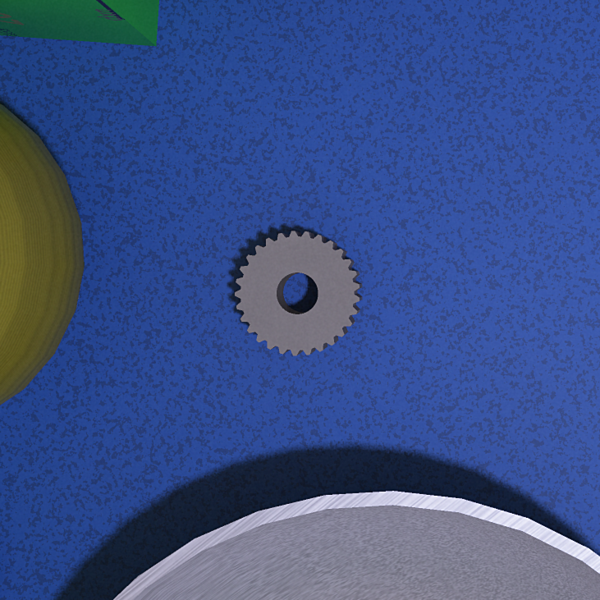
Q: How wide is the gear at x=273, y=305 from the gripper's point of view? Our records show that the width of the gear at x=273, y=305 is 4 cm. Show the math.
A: Actual span = 4.0 cm (as stated)
No estimate is needed, so the answer is 4.0 cm.
